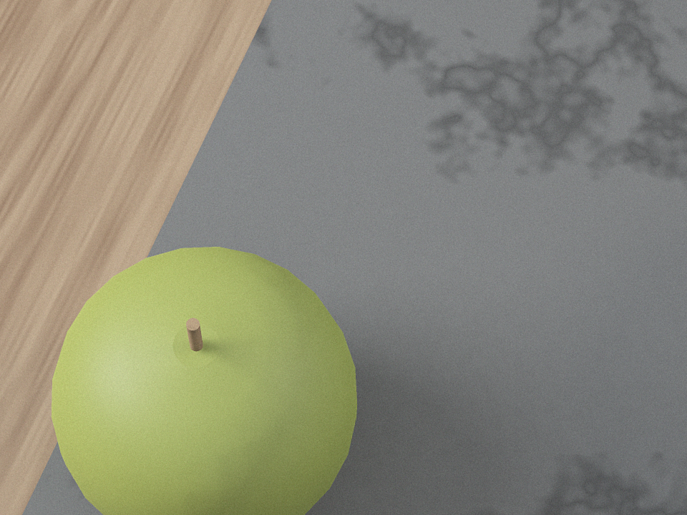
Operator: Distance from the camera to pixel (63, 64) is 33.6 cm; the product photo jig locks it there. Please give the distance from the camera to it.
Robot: 33.6 cm
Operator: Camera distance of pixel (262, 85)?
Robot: approx. 33.4 cm
